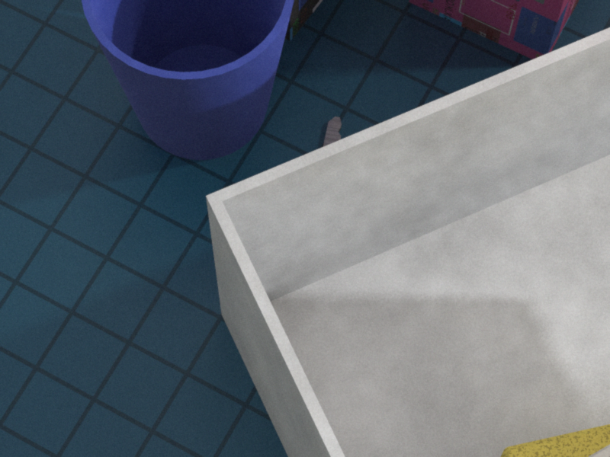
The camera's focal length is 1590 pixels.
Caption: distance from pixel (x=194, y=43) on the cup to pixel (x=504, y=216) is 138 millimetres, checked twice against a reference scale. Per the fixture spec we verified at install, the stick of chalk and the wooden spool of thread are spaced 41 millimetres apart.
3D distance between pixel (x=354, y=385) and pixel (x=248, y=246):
77 millimetres.
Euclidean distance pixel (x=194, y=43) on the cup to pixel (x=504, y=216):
138 millimetres.
